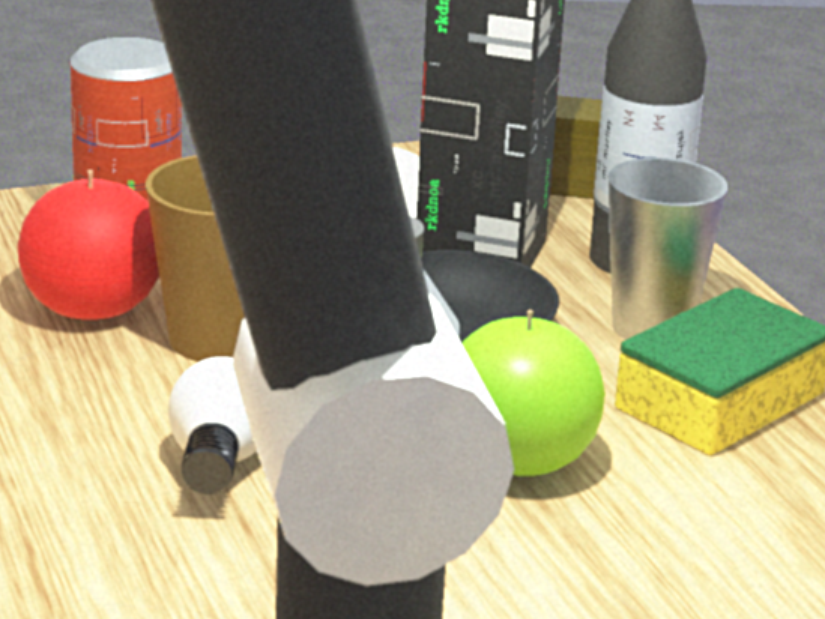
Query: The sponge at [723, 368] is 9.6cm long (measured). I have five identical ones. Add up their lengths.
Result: 48cm
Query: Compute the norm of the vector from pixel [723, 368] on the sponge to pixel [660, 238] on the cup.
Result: 7.9cm
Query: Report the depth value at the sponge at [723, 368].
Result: 83.7cm
